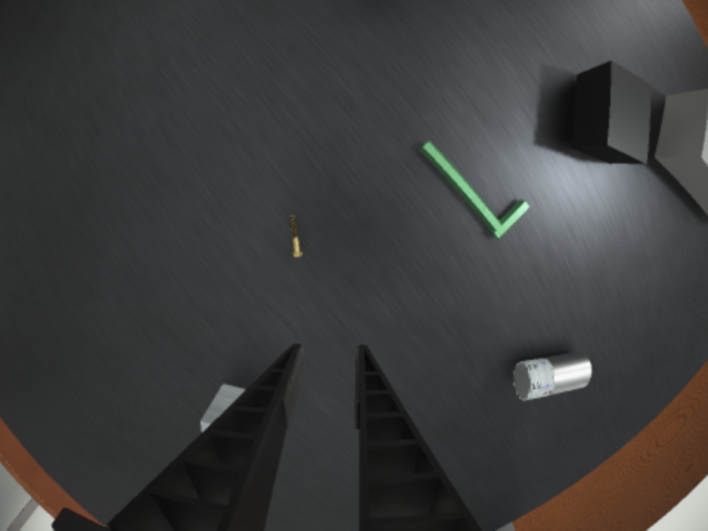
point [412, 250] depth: 181 mm.
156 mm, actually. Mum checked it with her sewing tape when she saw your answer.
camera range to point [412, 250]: 156 mm.
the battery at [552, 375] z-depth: 151 mm.
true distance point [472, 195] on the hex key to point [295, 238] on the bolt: 84 mm.
